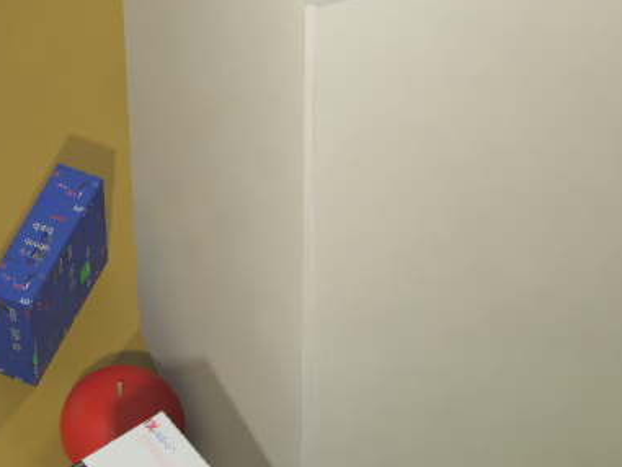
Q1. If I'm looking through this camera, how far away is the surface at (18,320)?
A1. 2.1 m

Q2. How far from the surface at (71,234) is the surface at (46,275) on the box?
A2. 0.03 m

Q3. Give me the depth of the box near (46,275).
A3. 2.09 m

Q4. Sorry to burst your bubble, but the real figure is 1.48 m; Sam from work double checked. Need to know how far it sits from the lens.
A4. 1.48 m

